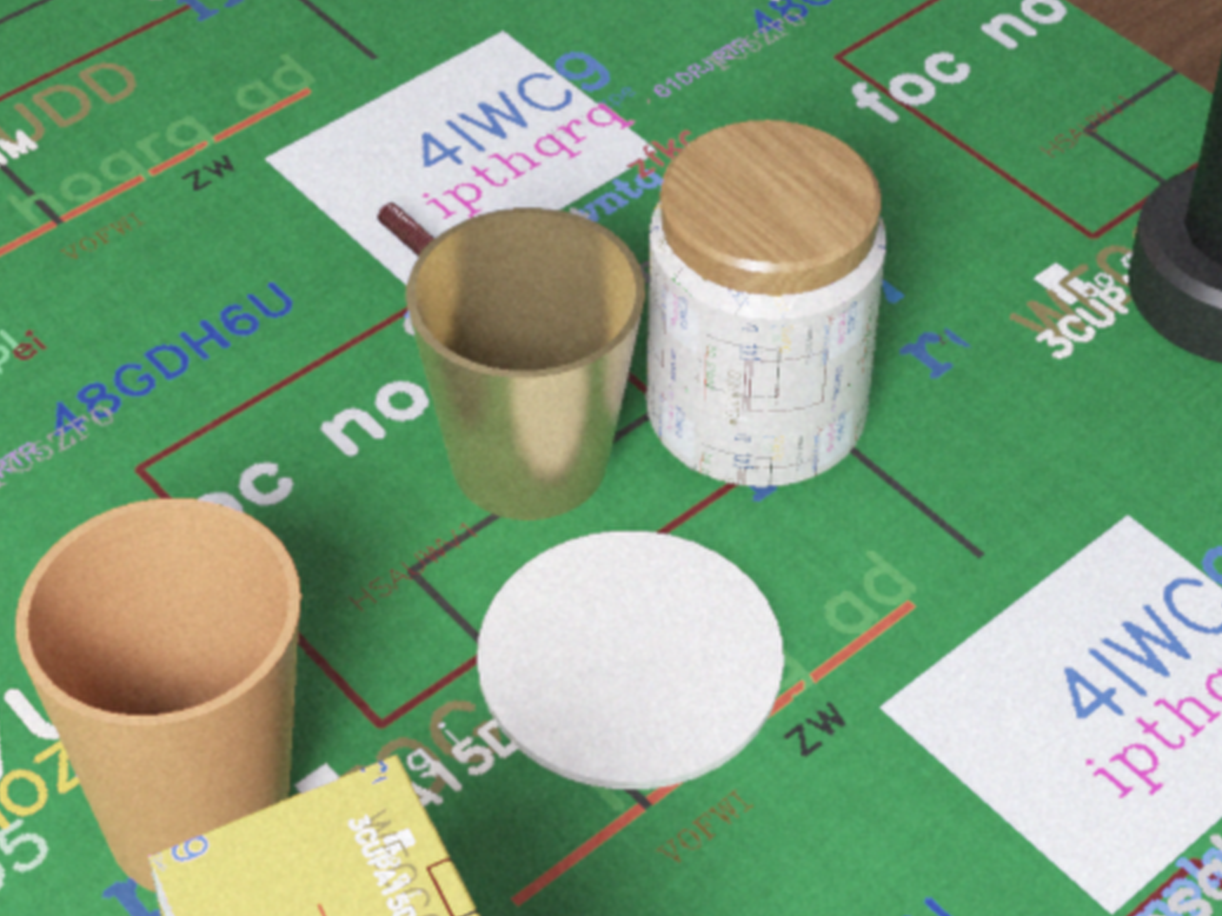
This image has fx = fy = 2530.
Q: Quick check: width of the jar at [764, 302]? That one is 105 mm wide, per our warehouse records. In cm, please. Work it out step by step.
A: Actual span = 10.5 cm, as given
Answer: 10.5 cm
